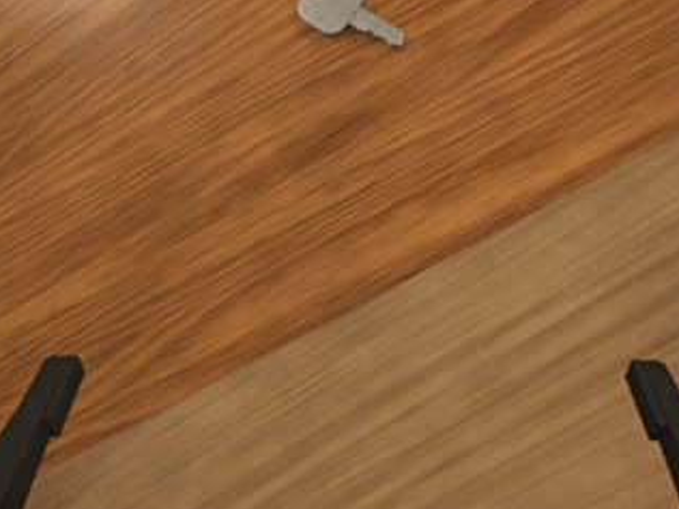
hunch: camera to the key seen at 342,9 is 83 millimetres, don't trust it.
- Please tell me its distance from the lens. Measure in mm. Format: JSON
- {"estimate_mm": 270}
